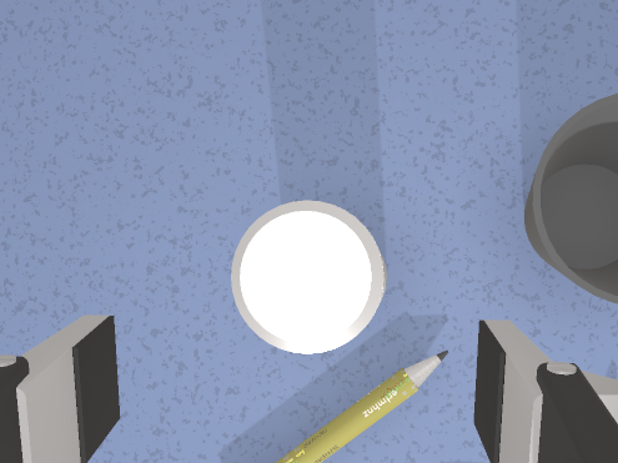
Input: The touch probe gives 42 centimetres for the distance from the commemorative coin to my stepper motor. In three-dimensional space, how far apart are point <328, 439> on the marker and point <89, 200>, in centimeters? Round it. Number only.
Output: 18
